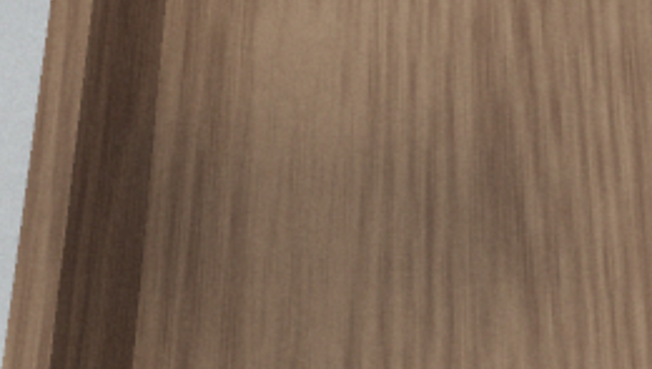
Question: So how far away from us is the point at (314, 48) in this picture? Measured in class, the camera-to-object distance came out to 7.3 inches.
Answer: 7.3 inches

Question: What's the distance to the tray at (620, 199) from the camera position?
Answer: 6.4 inches

